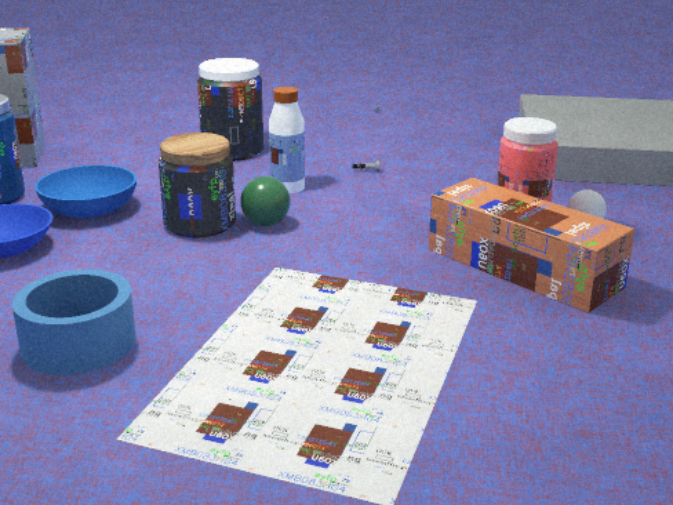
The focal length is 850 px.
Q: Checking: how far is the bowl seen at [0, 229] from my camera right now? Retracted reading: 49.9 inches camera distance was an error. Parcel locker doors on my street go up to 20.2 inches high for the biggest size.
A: approximately 37.2 inches
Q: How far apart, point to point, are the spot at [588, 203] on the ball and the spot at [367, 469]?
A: approximately 19.1 inches
